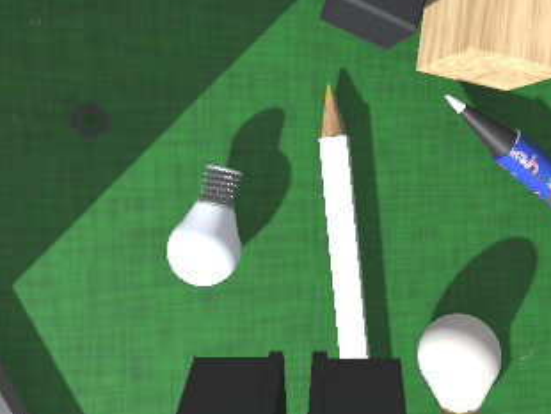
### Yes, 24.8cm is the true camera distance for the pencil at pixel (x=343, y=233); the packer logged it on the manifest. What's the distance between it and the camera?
24.8cm

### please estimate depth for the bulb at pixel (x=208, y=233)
22.3cm

